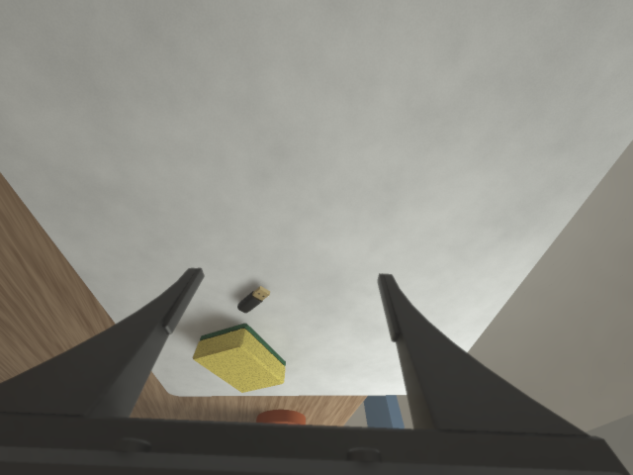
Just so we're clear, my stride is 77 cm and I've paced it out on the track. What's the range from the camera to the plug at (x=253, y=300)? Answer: Close to 23 cm.
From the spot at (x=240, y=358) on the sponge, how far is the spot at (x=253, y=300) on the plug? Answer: I get 8 cm.
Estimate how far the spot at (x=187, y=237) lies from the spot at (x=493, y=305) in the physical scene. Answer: My estimate is 31 cm.
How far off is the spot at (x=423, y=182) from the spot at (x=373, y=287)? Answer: It's about 11 cm.
